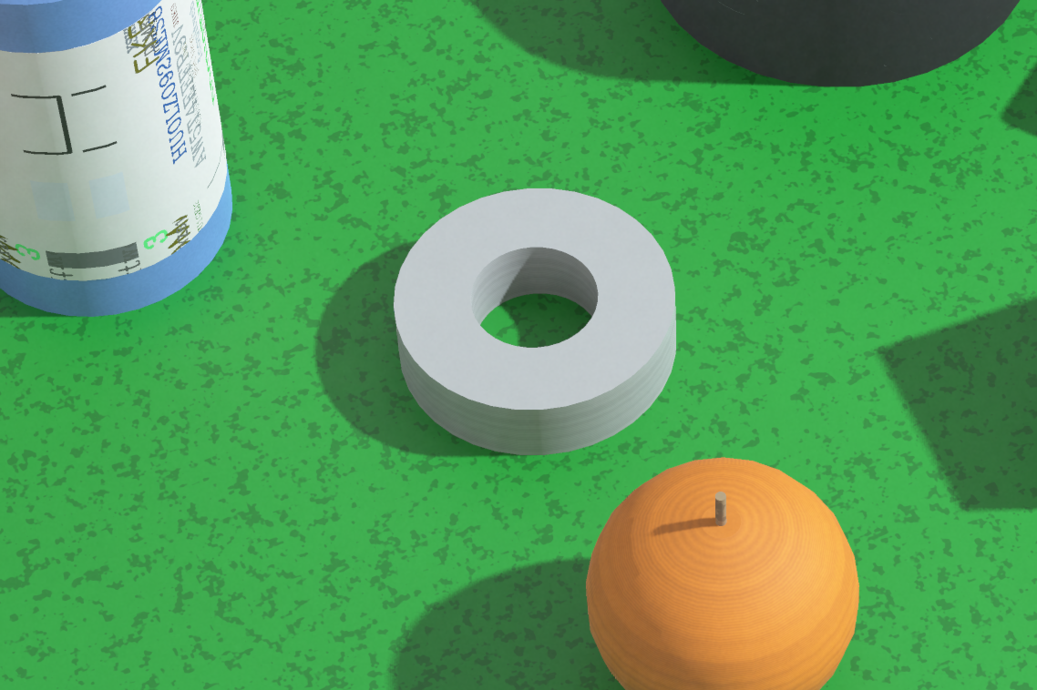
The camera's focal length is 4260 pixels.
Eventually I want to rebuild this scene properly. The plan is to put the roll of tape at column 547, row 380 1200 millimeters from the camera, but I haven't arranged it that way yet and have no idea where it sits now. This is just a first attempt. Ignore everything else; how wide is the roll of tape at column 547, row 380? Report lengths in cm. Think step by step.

Depth ≈ 106.1 cm
Opposite edges: (395, 321), (675, 321)
Span in pixels = 675 − 395 = 280 px
Real span = depth × span in pixels / focal length = 106.1 × 280 / 4260 = 7.0 cm
